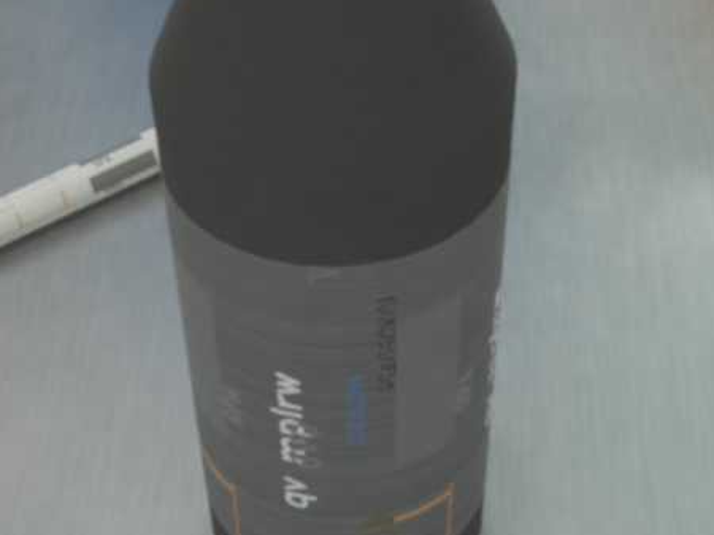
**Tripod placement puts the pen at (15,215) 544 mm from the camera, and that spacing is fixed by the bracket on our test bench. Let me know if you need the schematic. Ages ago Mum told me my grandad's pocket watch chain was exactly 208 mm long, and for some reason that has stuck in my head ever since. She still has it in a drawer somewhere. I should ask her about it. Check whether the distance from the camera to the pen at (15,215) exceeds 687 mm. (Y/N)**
N

